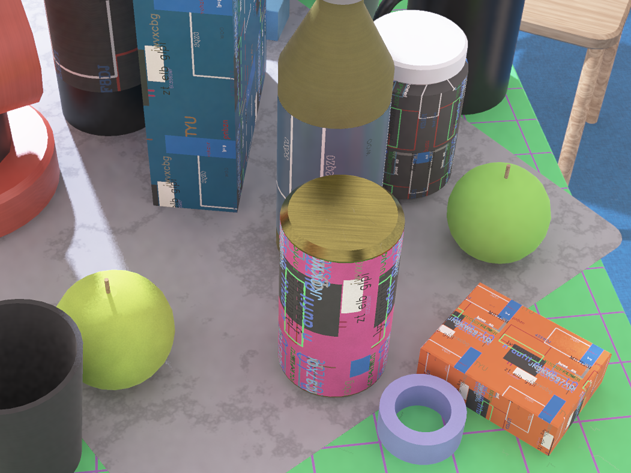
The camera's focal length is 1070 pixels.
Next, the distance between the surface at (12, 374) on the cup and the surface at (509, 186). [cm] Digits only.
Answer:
31.7
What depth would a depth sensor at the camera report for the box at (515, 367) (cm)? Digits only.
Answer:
61.1
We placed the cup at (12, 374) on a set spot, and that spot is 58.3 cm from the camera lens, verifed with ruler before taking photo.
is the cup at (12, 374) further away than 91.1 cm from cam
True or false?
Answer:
False.
